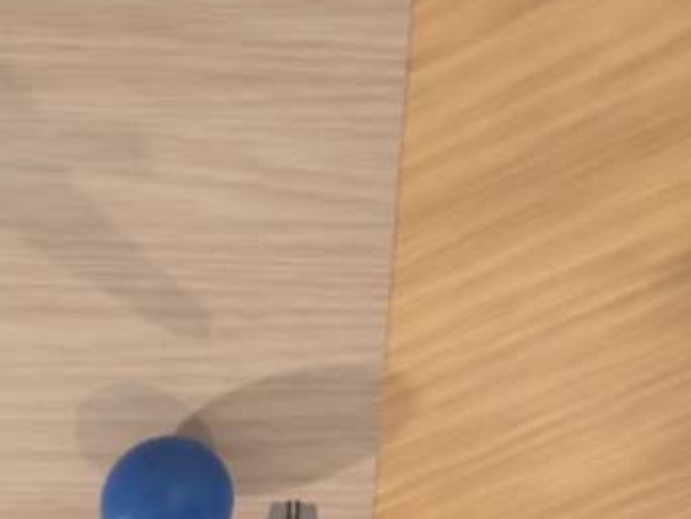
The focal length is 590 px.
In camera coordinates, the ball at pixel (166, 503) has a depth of 18 centimetres.
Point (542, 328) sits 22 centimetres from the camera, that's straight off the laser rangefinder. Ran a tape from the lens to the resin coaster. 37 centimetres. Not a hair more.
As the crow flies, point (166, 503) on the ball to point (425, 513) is 11 centimetres.
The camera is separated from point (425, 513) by 23 centimetres.
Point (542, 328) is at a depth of 22 centimetres.
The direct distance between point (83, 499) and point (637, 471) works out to 22 centimetres.
